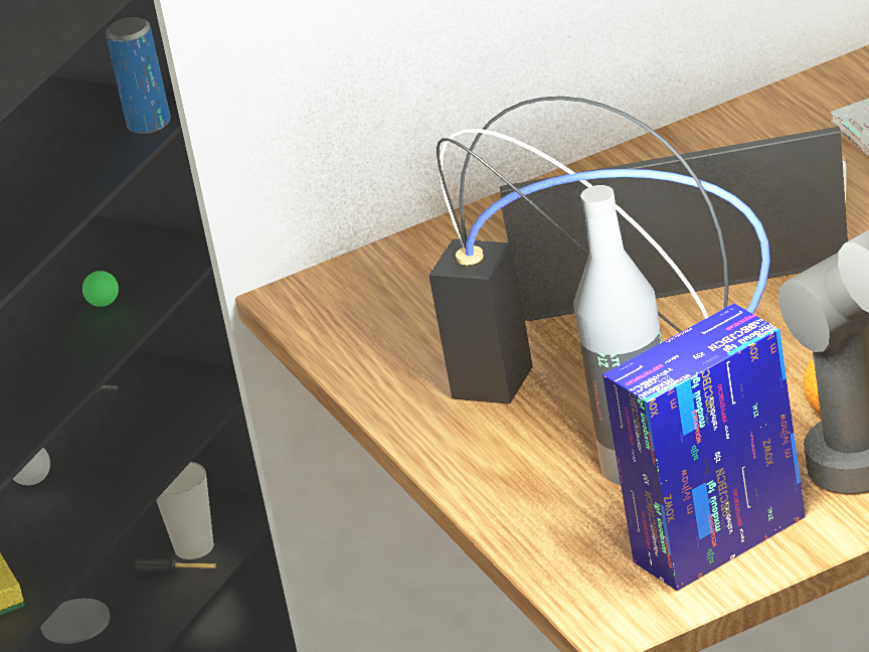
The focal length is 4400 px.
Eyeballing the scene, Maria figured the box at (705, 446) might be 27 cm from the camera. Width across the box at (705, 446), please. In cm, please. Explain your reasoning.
Depth ~ 398.1 cm
Endpoints: (616, 461), (793, 432)
Span in the image = sqrt((793 - 616)**2 + (461 - 432)**2) = 179 px
Actual span = depth * span in the image / focal length = 398.1 * 179 / 4400 = 16.2 cm
